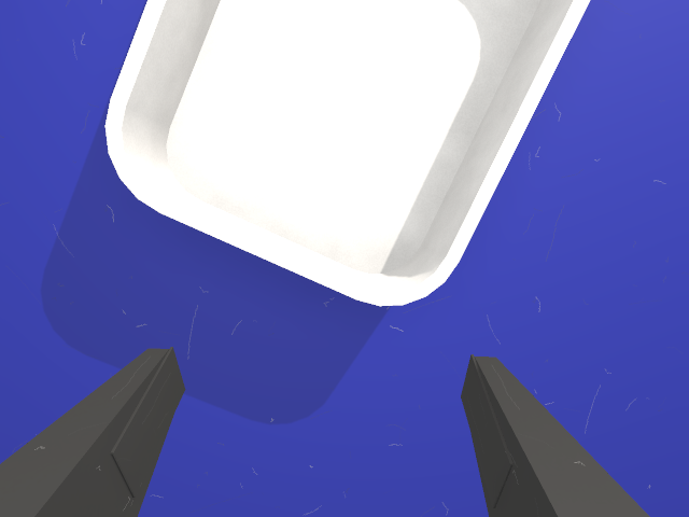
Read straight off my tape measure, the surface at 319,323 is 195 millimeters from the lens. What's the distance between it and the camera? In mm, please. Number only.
195
